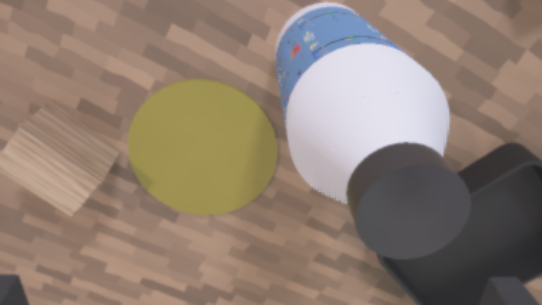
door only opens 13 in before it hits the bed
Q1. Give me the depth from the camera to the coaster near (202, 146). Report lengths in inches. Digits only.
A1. 11.3

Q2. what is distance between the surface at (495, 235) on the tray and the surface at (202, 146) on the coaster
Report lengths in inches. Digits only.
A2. 8.8

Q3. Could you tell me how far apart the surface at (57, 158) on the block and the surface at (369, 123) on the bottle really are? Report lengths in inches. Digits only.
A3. 7.2

